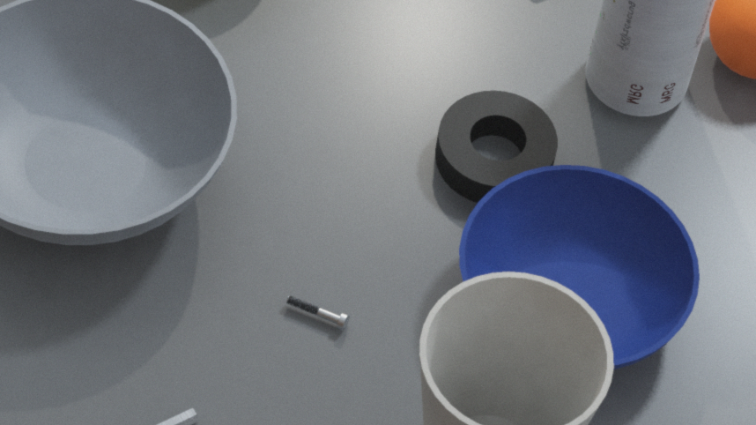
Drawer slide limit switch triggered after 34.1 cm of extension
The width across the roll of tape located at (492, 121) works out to 6.9 cm.
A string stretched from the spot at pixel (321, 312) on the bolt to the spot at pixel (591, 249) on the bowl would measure 15.7 cm.
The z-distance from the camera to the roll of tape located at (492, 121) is 119 cm.
